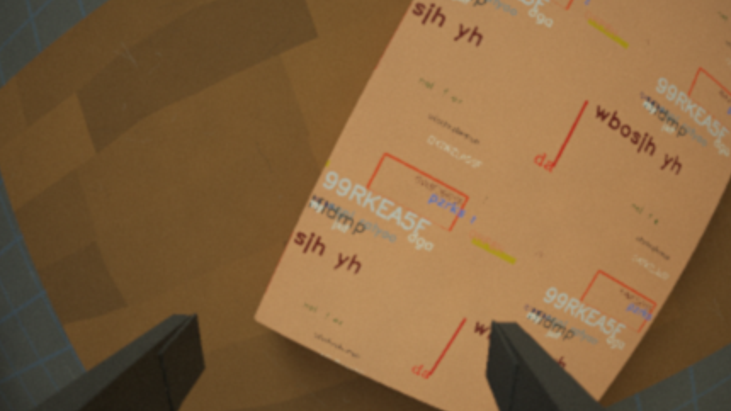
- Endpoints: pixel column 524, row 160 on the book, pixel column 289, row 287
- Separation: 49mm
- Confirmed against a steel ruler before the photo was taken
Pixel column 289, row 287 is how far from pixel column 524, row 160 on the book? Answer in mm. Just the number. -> 49
